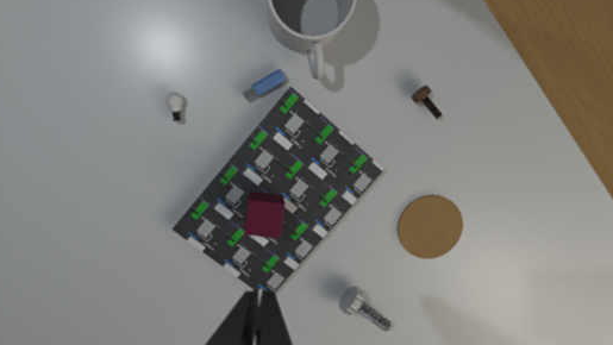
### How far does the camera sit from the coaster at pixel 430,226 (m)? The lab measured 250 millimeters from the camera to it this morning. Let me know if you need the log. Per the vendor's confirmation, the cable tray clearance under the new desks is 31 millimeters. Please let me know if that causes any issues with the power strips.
0.25 m

